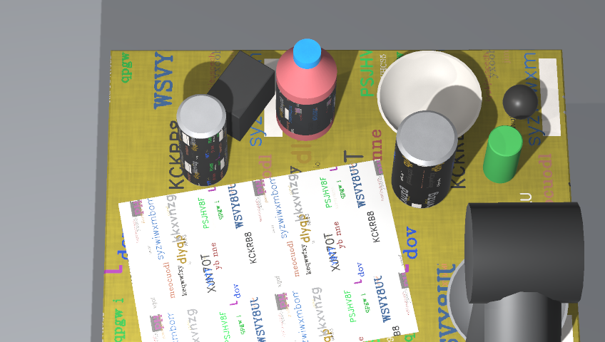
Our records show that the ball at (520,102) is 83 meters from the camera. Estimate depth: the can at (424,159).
~2.43 meters
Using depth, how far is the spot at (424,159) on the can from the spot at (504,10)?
~1.09 meters
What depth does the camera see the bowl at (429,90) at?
~2.6 meters
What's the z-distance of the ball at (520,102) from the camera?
That 83 meters doesn't fit this picture. I'd estimate 2.56 meters.
